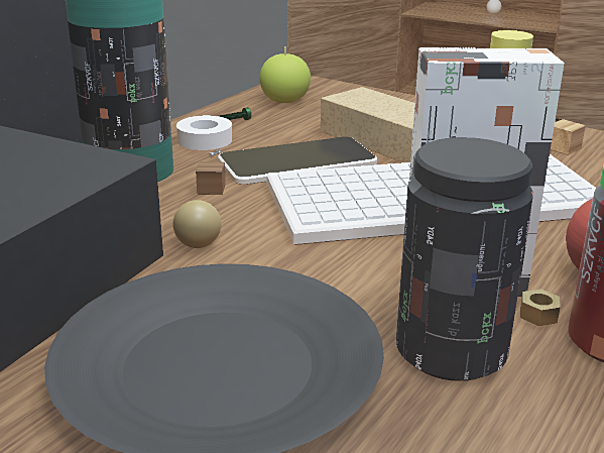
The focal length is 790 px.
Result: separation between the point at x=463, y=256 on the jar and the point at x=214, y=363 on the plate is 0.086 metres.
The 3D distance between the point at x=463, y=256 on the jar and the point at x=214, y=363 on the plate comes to 0.086 metres.
